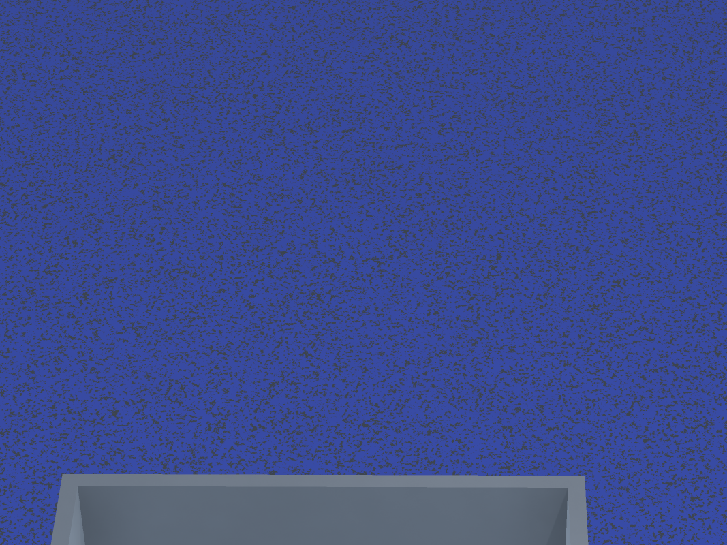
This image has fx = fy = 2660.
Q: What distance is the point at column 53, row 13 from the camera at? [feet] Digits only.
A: 11.6
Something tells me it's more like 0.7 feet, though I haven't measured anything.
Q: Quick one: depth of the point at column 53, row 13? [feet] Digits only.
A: 11.6
